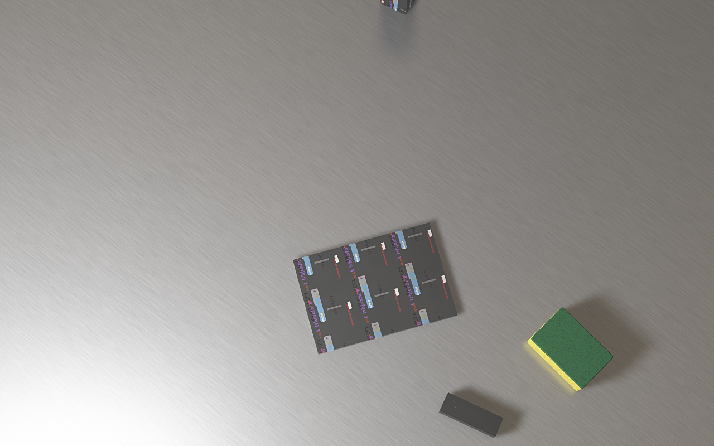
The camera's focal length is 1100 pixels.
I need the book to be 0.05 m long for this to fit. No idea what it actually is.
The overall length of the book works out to 0.2 m.
